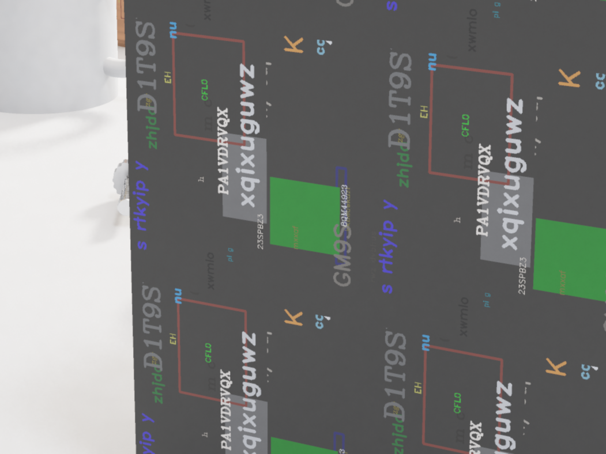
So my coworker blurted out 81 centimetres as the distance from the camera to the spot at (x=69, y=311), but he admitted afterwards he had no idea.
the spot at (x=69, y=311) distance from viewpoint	76.5 centimetres
